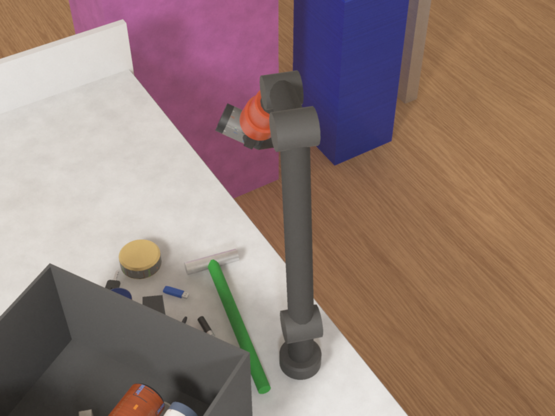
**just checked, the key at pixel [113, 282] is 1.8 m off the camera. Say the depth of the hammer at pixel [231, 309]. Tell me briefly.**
Depth: 1.72 m.

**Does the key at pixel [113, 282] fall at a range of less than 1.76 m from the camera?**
nope

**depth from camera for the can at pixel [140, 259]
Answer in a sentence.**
The camera is 1.8 m from the can at pixel [140, 259].

